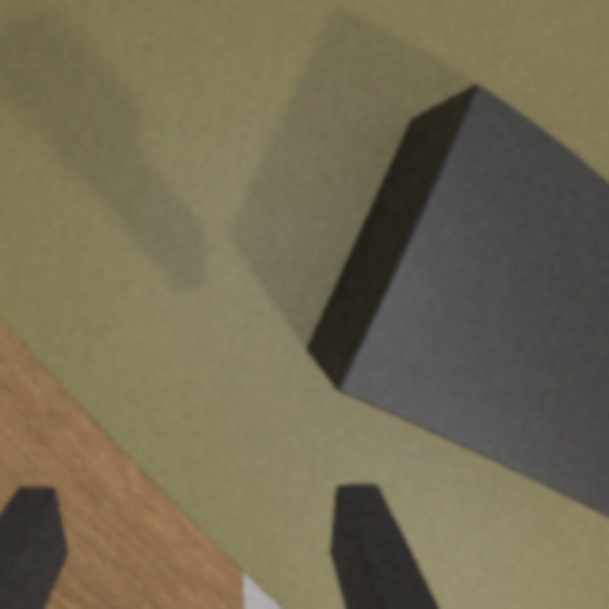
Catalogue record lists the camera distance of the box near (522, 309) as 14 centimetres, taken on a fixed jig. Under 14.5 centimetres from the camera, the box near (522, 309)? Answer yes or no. Yes.
